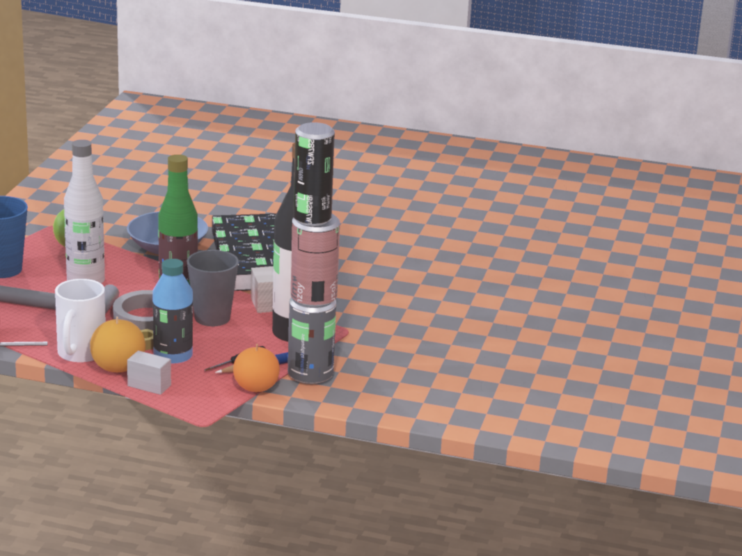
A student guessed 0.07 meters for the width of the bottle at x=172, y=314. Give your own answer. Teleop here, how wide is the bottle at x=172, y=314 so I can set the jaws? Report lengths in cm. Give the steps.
Depth ≈ 257.8 cm
Edges: (153, 311), (192, 311)
Apparent size = 192 - 153 = 39 px
Focal length ≈ 1800 px
True size = depth · apparent size / focal length = 257.8 · 39 / 1800 = 5.6 cm
